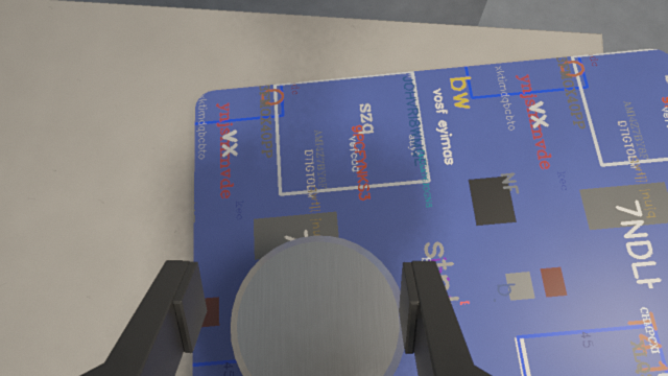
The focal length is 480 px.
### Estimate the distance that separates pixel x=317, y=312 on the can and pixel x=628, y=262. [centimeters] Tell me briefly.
I'd say 17.4 centimeters.

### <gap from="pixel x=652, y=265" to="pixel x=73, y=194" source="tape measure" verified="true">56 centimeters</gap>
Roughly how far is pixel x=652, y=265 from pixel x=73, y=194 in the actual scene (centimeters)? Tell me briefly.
No need to estimate: it's 56 centimeters.

